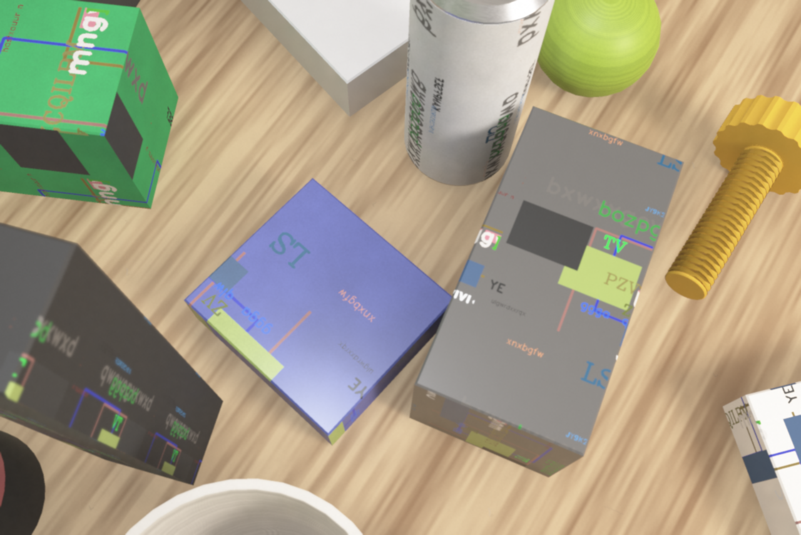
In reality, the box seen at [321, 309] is 8.8 cm wide.
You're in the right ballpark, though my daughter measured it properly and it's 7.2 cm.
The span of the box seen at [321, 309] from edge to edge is 7.2 cm.
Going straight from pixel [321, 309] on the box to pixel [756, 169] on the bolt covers 16.8 cm.
